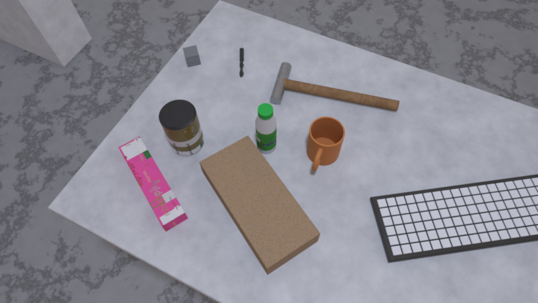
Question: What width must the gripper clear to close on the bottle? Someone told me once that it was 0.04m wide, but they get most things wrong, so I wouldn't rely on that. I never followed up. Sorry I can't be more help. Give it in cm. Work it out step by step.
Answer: Depth ≈ 76.7 cm
Edge pixels: (255, 128), (276, 128)
Apparent size = 276 - 255 = 21 px
Focal length ≈ 390 px
Actual size = depth · apparent size / focal length = 76.7 · 21 / 390 = 4.1 cm
